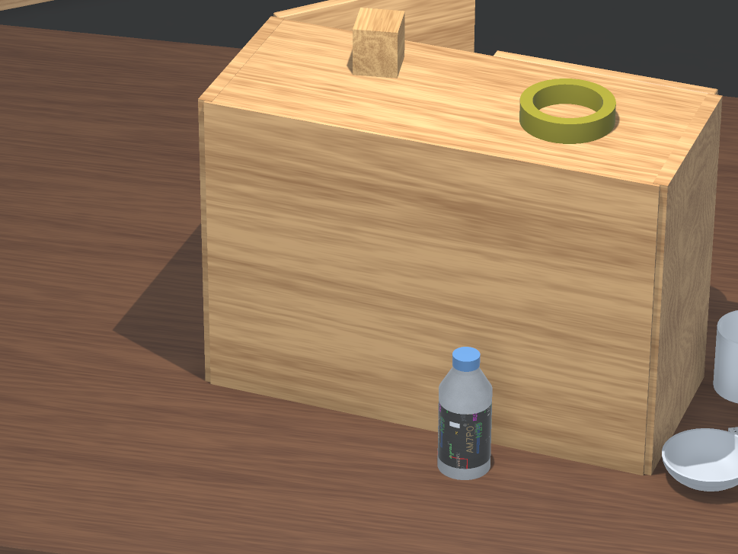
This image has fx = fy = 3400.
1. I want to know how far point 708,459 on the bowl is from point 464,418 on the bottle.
0.3 m or so.
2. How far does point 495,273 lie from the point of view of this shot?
About 3.7 m.
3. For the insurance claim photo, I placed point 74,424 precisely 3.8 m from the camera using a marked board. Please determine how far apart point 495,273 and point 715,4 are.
It comes to 2.8 m.
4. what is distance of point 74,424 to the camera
The depth is 3.8 m.
